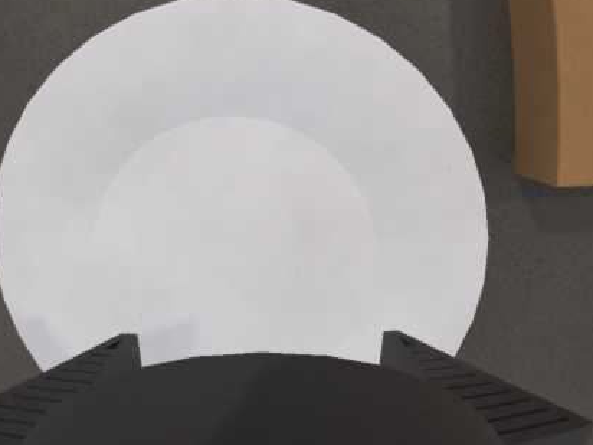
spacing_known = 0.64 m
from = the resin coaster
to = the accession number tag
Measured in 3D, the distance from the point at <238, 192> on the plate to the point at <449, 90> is 0.1 m.
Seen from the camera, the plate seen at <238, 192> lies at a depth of 0.19 m.
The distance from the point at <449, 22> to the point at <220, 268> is 0.15 m.
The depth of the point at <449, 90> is 0.19 m.
